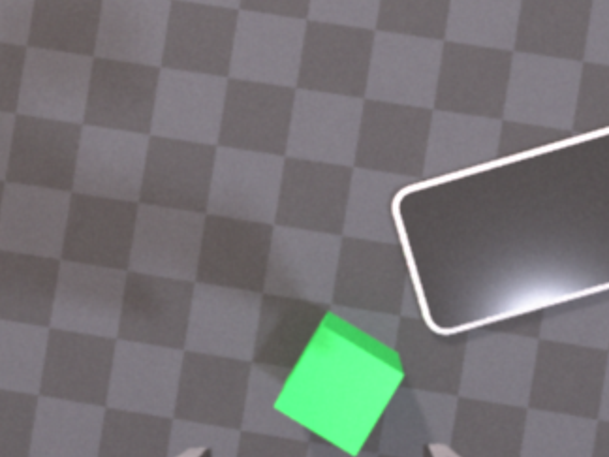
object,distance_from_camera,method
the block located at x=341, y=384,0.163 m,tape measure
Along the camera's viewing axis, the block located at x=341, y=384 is 0.163 m out.
